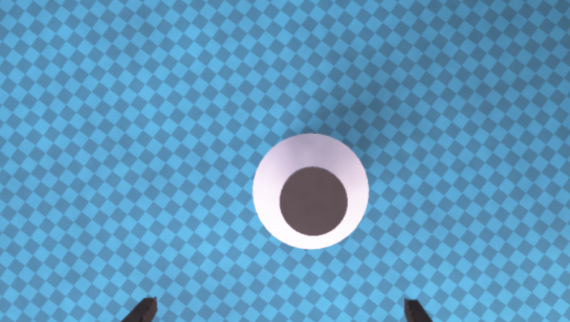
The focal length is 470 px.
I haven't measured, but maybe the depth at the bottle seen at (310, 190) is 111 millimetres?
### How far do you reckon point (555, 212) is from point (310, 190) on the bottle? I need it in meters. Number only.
0.259

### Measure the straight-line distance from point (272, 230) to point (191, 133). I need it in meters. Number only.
0.149

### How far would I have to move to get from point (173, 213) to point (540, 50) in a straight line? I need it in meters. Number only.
0.317

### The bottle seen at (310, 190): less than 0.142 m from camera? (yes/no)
no

